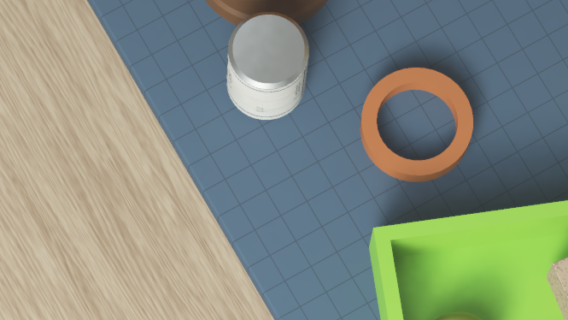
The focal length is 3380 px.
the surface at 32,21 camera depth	393cm.
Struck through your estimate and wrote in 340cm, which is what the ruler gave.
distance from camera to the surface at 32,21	340cm.
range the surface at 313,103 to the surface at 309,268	14cm.
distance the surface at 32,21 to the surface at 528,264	84cm.
